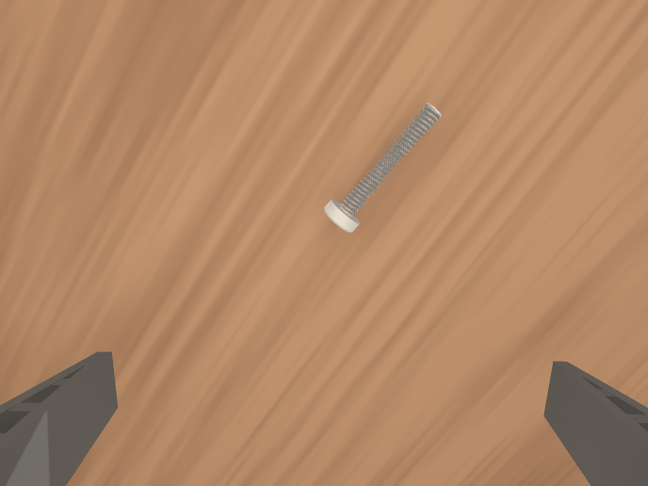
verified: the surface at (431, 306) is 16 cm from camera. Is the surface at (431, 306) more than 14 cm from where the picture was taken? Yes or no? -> yes
